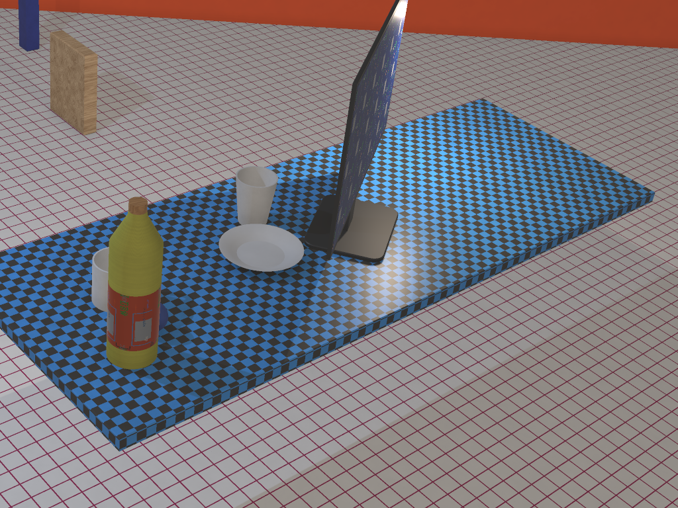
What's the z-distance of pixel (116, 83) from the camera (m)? About 4.2 metres.
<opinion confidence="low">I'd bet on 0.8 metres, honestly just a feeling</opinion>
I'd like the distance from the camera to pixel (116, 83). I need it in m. About 4.2 metres.
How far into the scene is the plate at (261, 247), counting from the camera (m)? About 2.3 metres.
